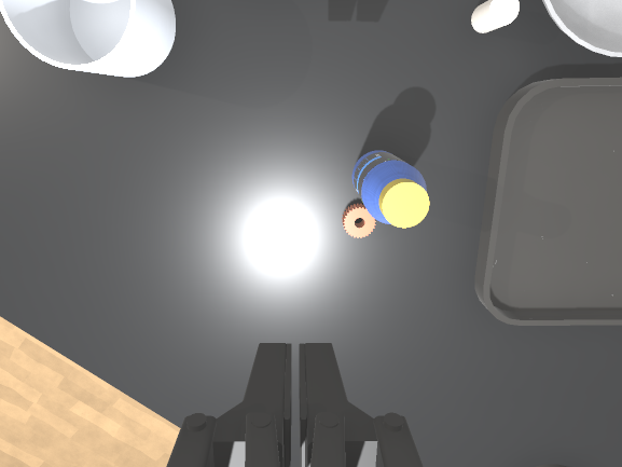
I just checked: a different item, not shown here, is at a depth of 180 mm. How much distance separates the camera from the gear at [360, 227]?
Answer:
376 mm
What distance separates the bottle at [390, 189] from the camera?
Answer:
265 mm
